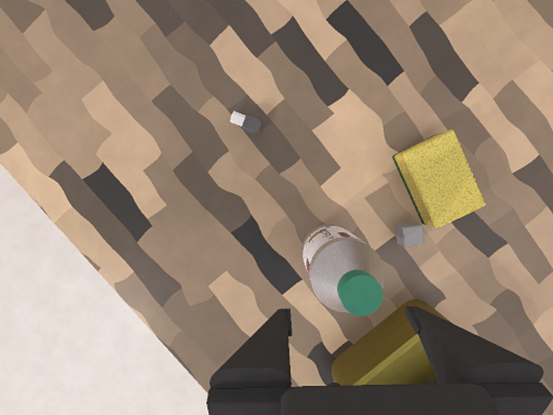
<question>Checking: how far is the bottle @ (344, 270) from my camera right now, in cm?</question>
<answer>21.8 centimeters</answer>
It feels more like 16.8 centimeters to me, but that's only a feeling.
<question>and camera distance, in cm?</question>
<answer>21.8 centimeters</answer>
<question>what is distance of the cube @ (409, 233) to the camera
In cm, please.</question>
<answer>31 centimeters</answer>
